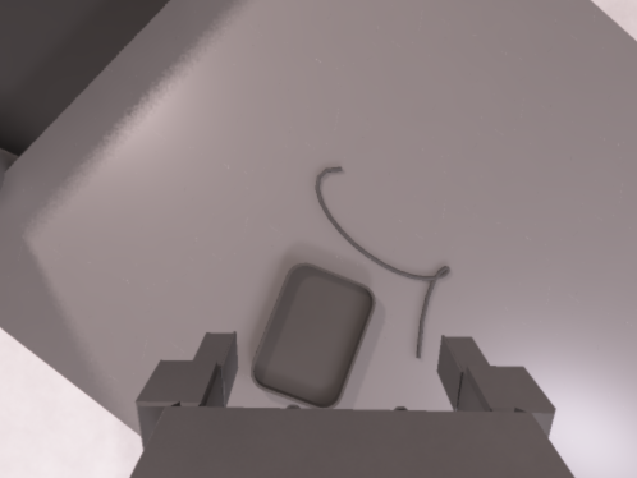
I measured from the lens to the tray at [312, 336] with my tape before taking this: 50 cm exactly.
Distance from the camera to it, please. 50 cm
